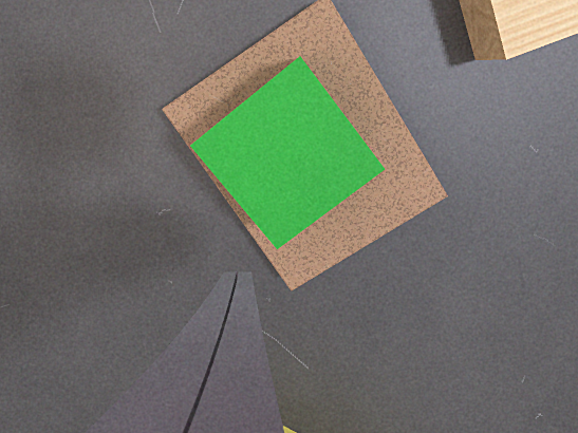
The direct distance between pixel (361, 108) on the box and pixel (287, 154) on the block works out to 59 millimeters.
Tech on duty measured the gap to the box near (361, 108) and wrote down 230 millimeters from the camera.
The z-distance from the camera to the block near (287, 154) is 187 millimeters.
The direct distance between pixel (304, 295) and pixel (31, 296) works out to 144 millimeters.
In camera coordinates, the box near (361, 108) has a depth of 230 millimeters.
